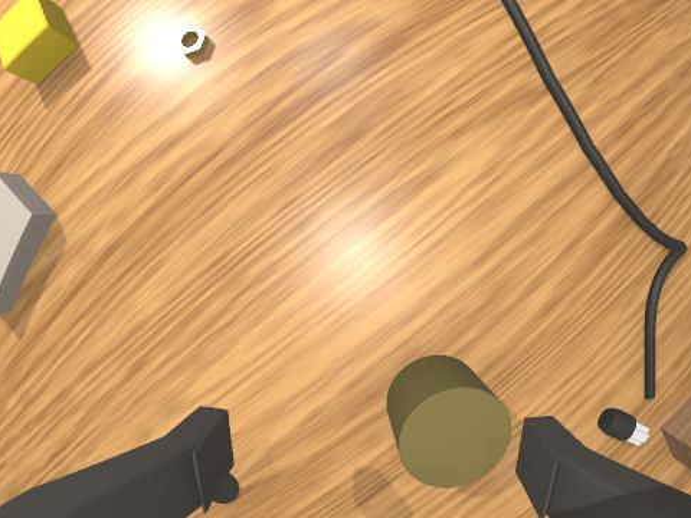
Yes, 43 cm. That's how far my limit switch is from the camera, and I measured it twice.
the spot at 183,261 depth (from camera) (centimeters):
17.8
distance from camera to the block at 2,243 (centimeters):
15.5
